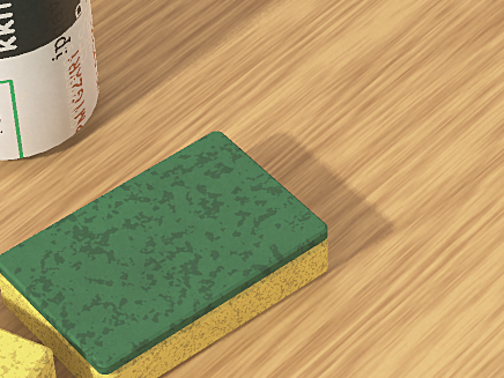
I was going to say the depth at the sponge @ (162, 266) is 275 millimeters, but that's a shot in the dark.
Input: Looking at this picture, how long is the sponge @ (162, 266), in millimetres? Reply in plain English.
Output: The true length of the sponge @ (162, 266), not its pixel size, is 105 millimeters.
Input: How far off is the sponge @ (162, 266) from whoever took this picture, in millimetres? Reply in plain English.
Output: The sponge @ (162, 266) sits 825 millimeters from the camera.
